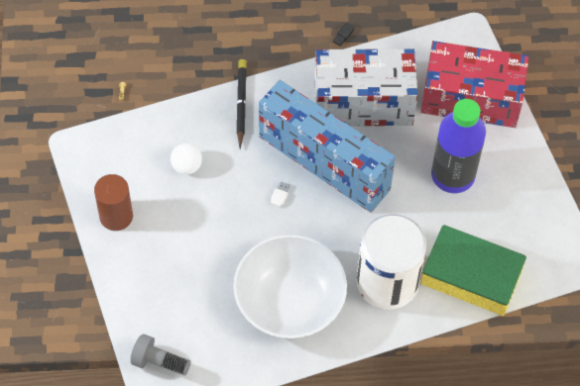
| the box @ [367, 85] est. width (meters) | 0.12 |
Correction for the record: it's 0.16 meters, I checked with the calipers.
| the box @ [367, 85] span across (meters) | 0.16 |
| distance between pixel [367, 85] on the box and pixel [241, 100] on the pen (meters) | 0.21 |
